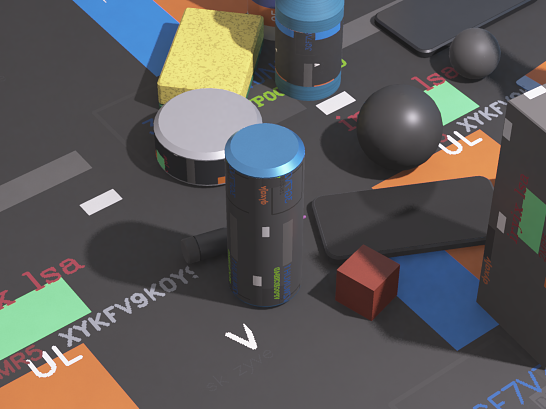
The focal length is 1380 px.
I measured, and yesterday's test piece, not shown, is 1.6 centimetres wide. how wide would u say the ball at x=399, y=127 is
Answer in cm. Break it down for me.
Distance ≈ 105.9 cm
Opposite edges: (368, 158), (430, 96)
Apparent size = √((430 − 368)² + (158 − 96)²) = 88 px
True size = distance × apparent size / focal length = 105.9 × 88 / 1380 = 6.8 cm
